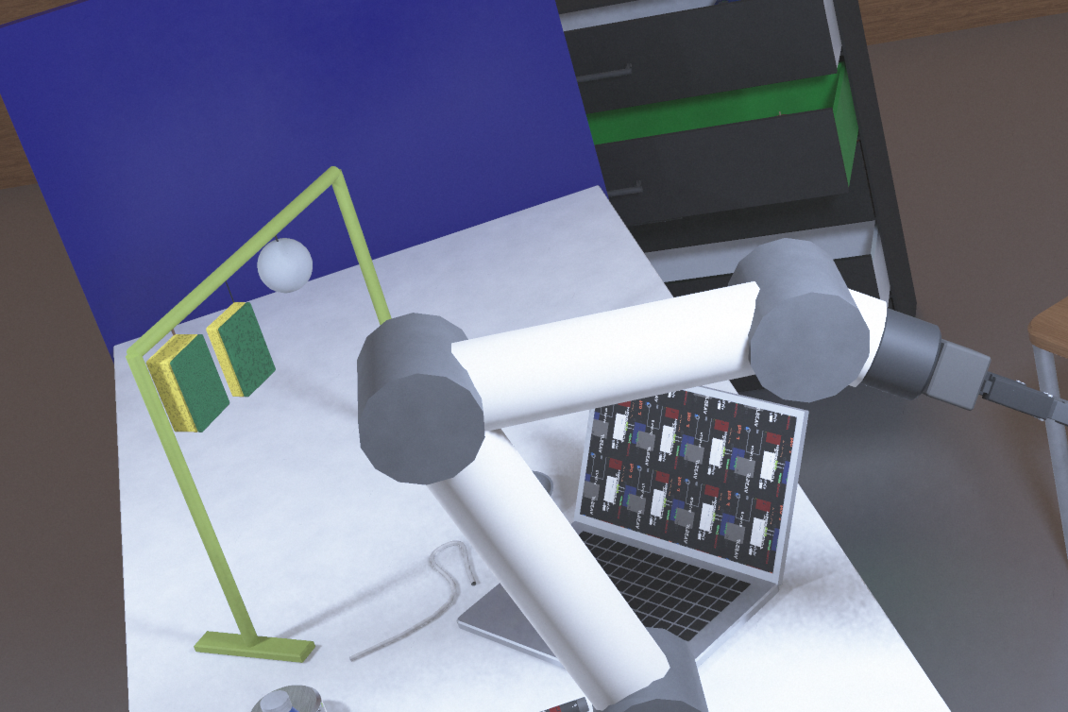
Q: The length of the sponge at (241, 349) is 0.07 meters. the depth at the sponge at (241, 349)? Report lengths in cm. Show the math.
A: Physical size = 7.0 cm (your figure)
Opposite edges: (225, 310), (256, 388)
Size in pixels = sqrt((256 - 225)**2 + (388 - 310)**2) = 84 px
Focal length ~ 2010 px
Distance from the camera = focal length * physical size / size in pixels = 2010 * 7.0 / 84 = 167.5 cm
